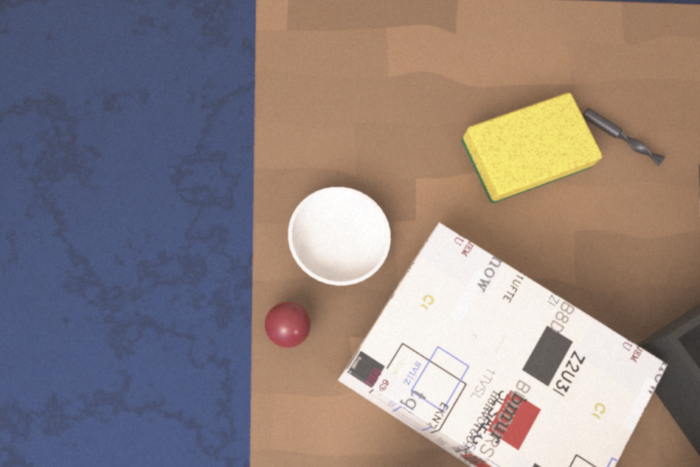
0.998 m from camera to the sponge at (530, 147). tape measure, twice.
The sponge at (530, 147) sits 0.998 m from the camera.
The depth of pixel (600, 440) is 0.854 m.
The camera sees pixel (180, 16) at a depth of 2.273 m.
